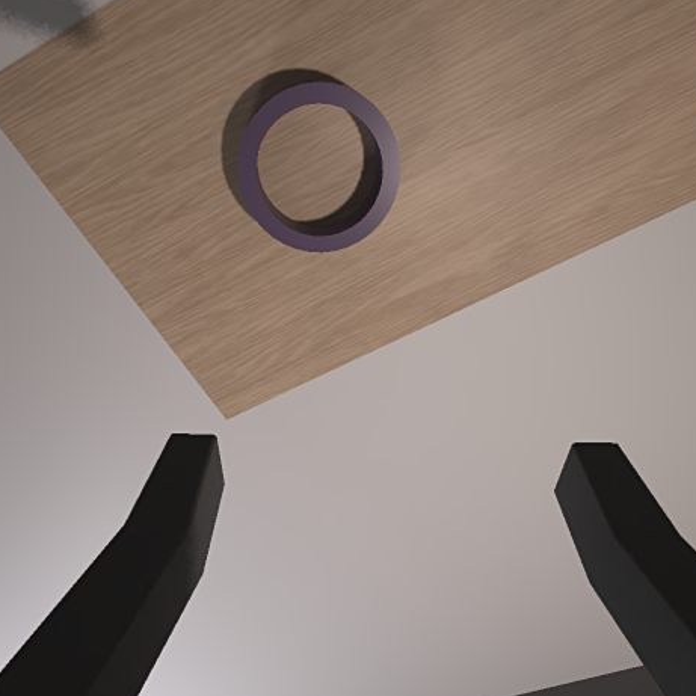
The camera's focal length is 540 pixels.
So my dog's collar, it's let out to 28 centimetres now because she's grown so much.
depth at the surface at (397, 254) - 38.3 centimetres
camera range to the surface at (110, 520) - 47.5 centimetres
